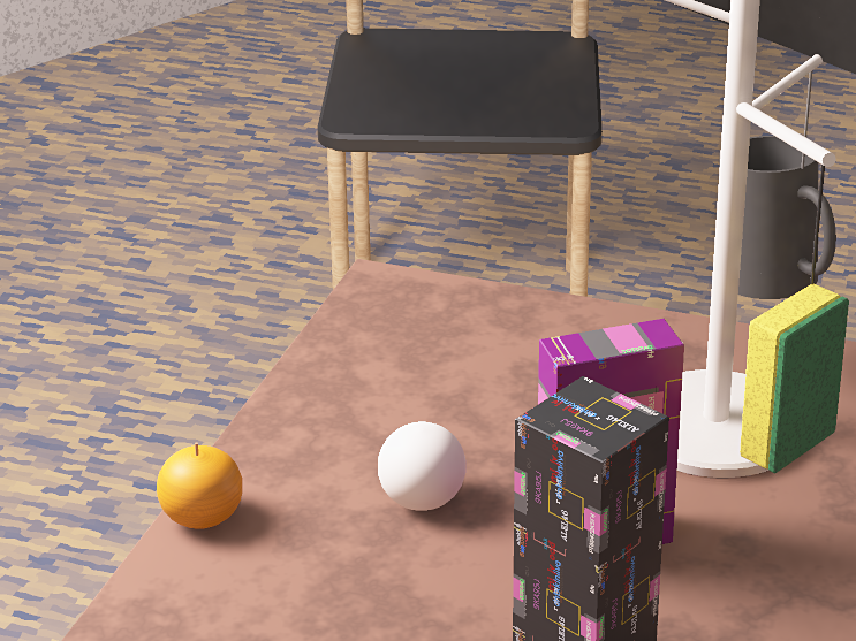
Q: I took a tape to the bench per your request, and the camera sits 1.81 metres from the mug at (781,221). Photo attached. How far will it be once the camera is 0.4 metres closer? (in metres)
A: 1.41 metres
